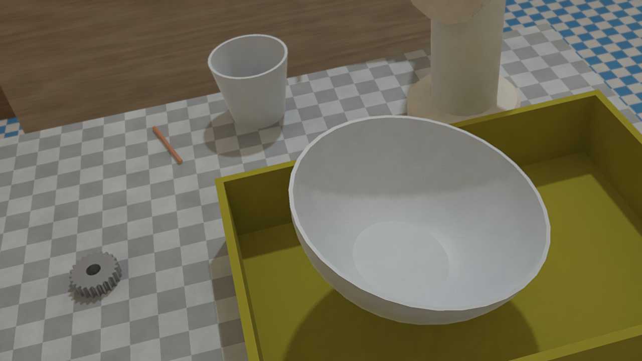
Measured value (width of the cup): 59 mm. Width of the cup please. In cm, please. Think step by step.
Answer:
True size ≈ 5.9 cm (your figure)
No estimate is needed, so the answer is 5.9 cm.
